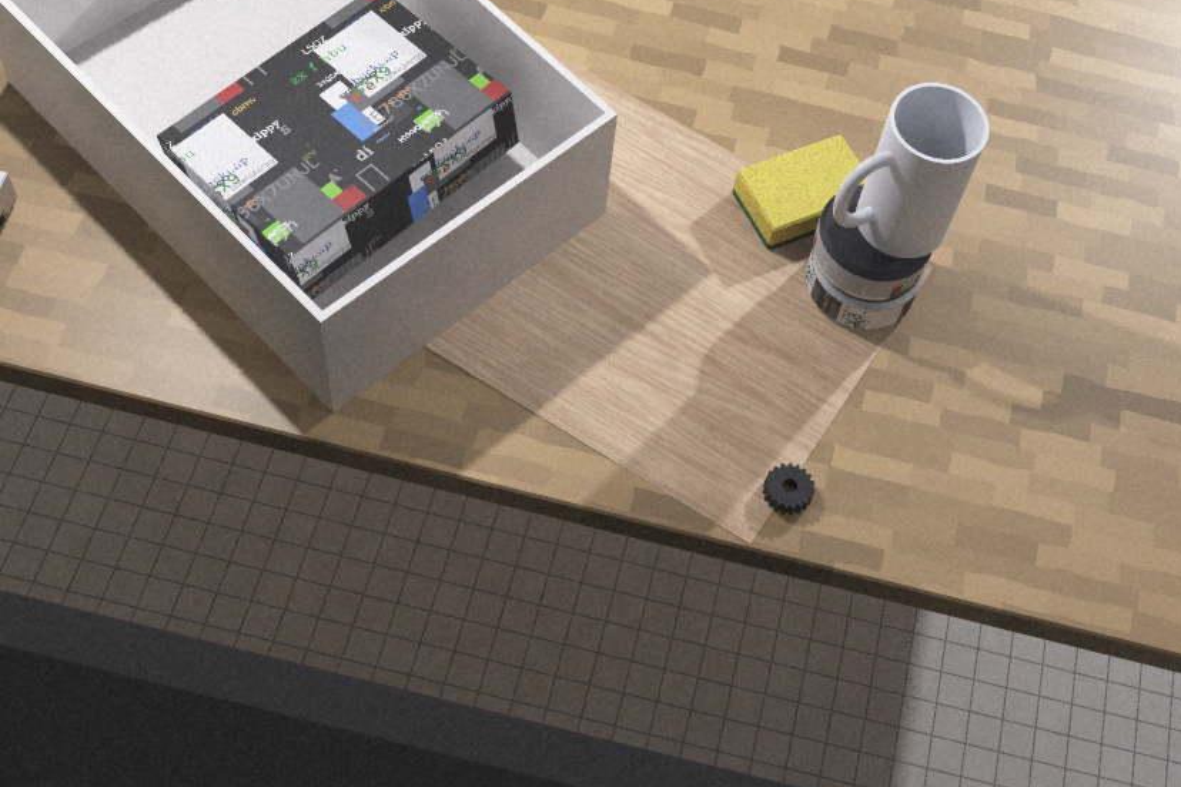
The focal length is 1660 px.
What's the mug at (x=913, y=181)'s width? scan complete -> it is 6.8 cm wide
6.8 cm.

